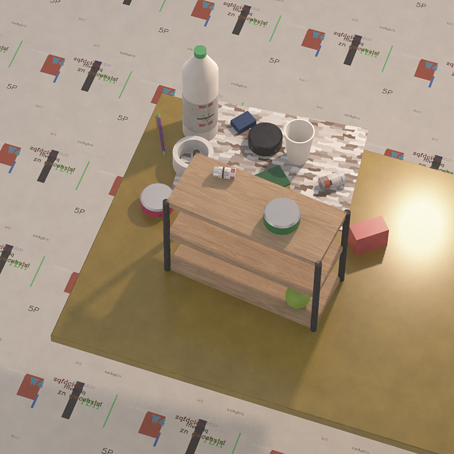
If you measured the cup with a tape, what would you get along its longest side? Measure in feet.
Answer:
I make the cup about 0.4 ft.
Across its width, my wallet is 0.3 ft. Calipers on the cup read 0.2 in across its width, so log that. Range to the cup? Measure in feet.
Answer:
It's roughly 18.4 ft from the lens.
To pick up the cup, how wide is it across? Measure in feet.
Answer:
About 0.2 ft, going by the photo. Is 0.2 in a typo?
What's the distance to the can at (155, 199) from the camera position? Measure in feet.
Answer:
Somewhere near 18.1 ft.
